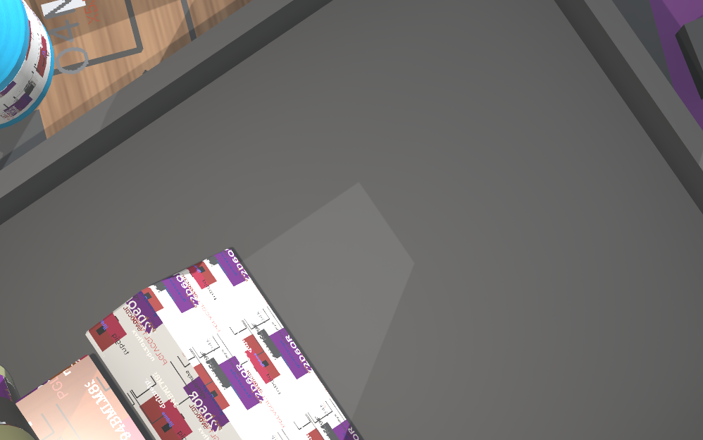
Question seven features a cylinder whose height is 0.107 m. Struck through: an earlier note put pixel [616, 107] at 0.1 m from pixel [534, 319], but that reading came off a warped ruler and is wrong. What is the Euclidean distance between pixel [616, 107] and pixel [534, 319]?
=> 0.111 m
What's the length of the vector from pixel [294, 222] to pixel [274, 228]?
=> 0.01 m
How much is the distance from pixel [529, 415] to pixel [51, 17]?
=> 0.303 m
